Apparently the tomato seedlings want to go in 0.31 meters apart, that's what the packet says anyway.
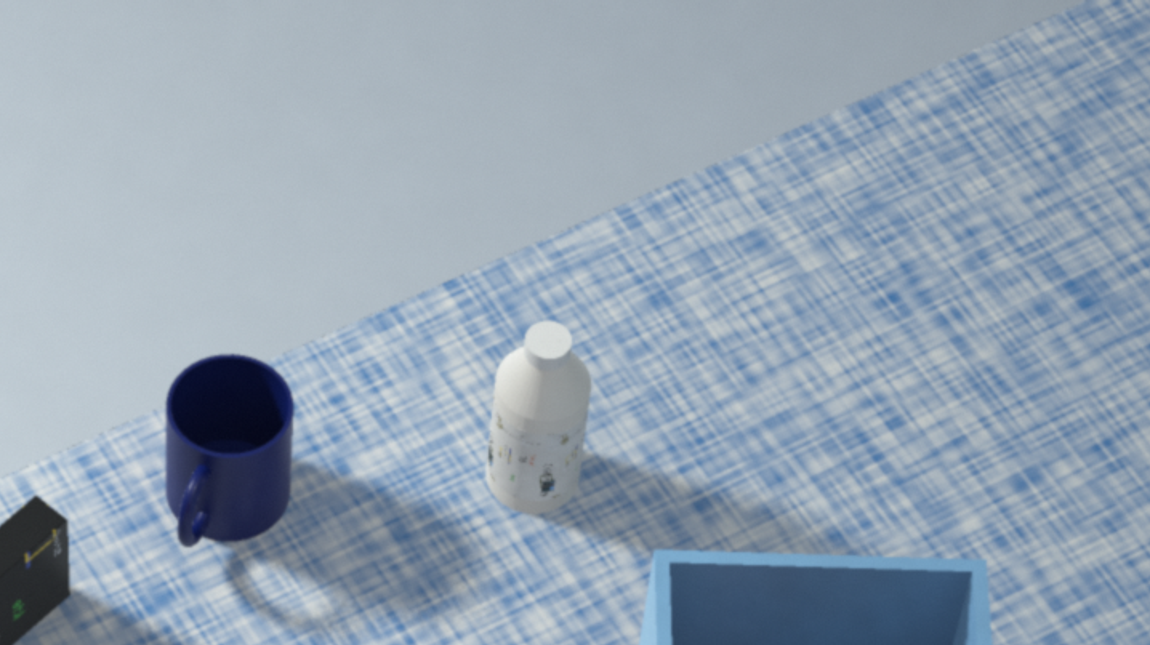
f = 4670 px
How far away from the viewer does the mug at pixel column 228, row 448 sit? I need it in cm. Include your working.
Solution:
Real size ≈ 12.3 cm
Edge pixels: (229, 354), (229, 541)
Apparent size = 541 − 354 = 187 px
Depth = focal length × real size / apparent size = 4670 × 12.3 / 187 = 307.2 cm
